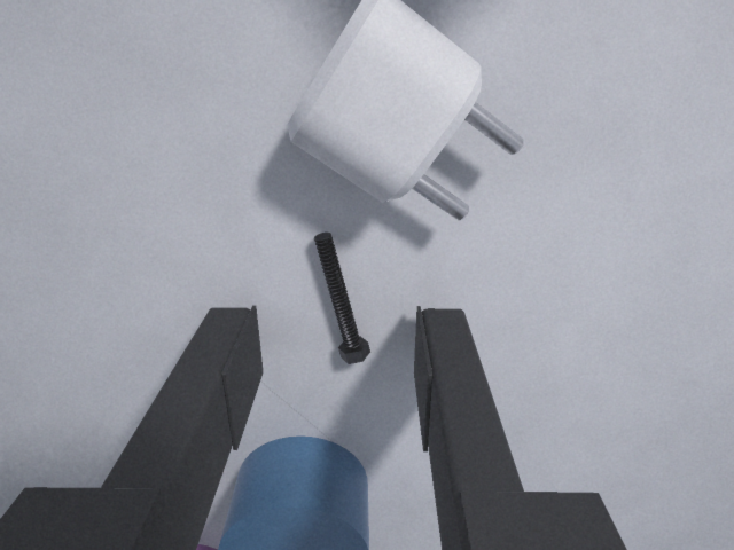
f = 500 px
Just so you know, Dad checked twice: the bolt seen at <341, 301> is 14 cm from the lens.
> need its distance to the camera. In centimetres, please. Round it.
According to the information above, 14 cm.
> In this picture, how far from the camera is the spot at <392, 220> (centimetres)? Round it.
The depth is 14 cm.
